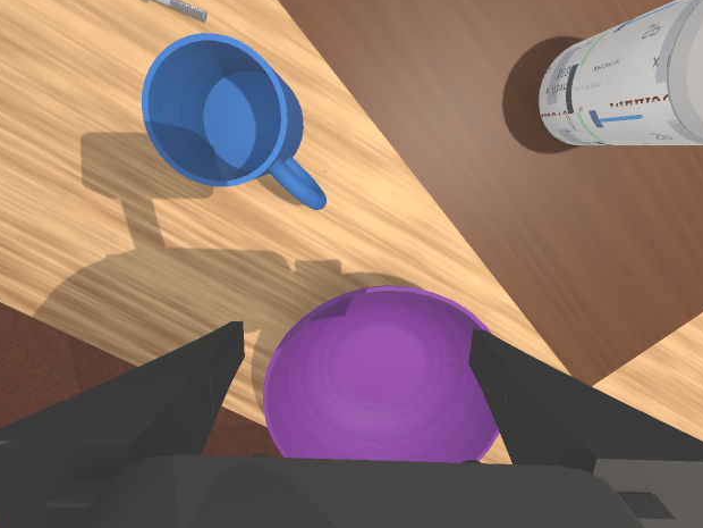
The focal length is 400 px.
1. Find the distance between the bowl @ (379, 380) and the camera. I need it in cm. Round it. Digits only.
33
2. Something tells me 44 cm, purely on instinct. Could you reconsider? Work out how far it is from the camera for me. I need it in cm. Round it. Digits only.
33
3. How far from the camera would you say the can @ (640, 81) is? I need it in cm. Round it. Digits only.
18
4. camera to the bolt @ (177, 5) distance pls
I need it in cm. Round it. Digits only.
25
